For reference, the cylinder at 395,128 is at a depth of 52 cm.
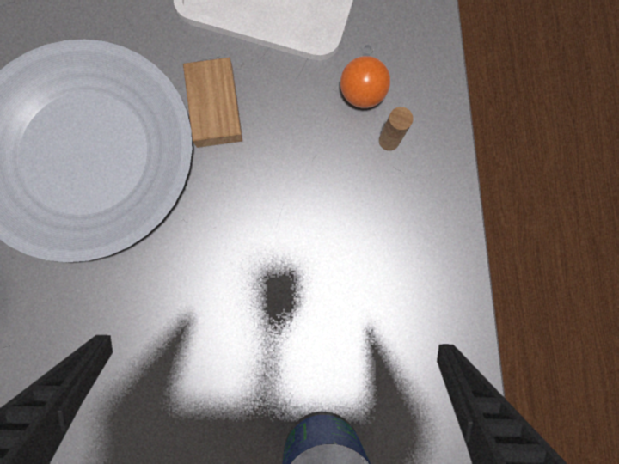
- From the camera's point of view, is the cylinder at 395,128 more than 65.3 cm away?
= no
